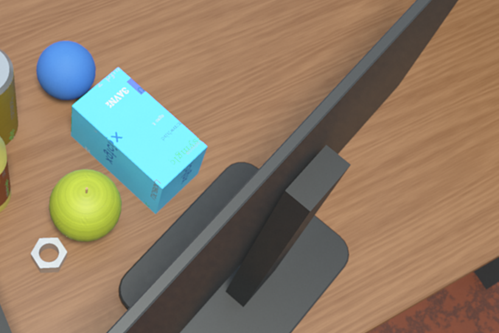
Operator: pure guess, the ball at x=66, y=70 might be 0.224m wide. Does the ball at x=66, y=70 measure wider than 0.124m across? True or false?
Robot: false
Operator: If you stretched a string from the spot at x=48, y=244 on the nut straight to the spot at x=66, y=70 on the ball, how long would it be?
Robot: Around 0.189m, point to point.
